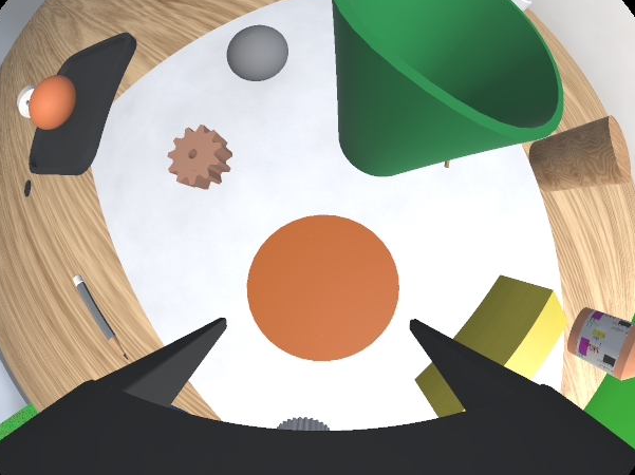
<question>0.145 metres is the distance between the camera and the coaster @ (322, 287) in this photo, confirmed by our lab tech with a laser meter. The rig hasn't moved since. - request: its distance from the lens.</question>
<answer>The distance between the lens and the coaster @ (322, 287) is 0.145 metres.</answer>
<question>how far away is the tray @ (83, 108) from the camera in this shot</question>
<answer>The range from the camera to the tray @ (83, 108) is 0.136 metres.</answer>
